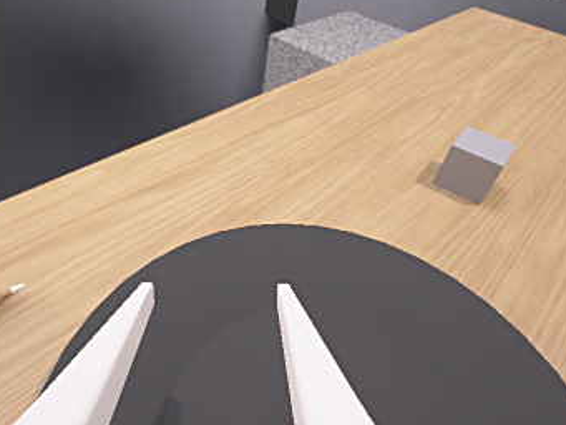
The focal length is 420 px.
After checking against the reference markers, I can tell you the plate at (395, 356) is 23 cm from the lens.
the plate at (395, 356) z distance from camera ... 23 cm
